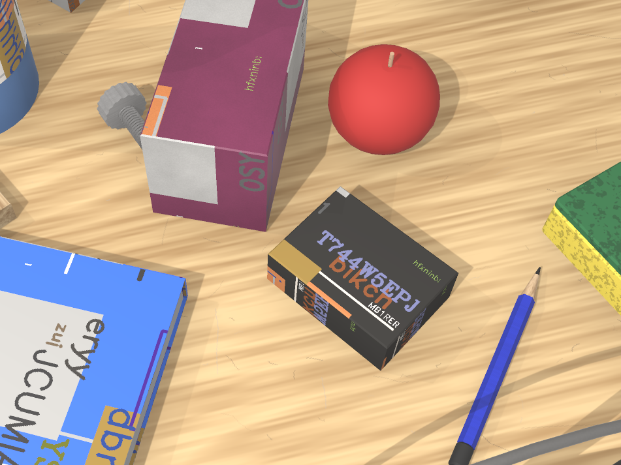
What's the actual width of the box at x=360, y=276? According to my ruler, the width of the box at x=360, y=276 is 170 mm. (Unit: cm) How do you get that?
Actual span = 17.0 cm (given)
No estimate is needed, so the answer is 17.0 cm.
